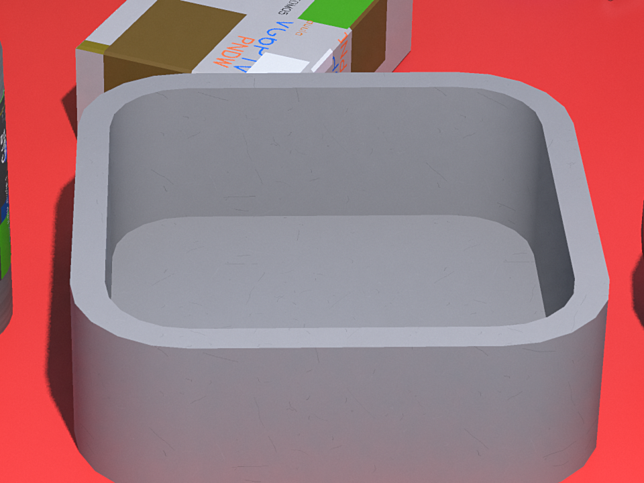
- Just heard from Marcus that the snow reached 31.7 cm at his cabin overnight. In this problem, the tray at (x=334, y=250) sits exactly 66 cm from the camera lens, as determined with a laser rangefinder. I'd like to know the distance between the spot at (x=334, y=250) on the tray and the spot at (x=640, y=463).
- ~9.5 cm
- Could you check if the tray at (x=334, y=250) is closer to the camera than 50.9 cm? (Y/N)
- N
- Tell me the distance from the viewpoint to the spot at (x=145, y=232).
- ~66.5 cm
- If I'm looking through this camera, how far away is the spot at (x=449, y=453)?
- ~58.4 cm
